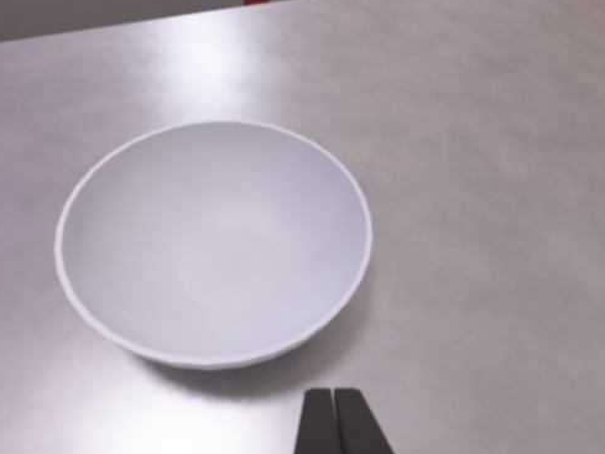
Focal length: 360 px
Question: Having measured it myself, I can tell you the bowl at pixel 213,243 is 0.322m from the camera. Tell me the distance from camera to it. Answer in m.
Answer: 0.322

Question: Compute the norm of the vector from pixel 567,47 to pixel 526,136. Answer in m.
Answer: 0.351

